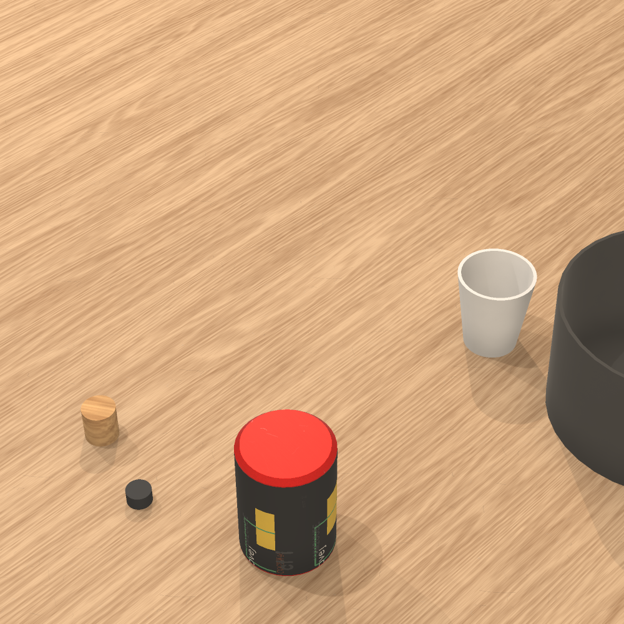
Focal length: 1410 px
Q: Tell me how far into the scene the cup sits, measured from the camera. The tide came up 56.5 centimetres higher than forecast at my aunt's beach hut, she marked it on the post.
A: 118.1 centimetres
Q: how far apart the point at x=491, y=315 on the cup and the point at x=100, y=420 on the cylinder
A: 33.6 centimetres
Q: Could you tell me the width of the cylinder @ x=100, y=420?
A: 2.7 centimetres
